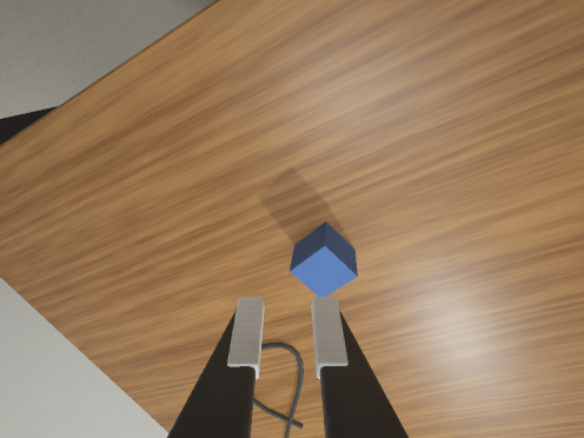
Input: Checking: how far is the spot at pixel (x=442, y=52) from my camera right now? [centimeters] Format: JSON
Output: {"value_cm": 18.5}
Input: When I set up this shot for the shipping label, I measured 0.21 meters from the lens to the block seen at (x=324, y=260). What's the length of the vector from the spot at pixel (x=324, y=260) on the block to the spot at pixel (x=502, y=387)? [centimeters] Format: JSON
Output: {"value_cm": 23.8}
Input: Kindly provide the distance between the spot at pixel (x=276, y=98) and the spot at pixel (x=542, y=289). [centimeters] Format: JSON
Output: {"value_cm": 24.3}
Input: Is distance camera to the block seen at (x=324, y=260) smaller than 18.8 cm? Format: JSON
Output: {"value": false}
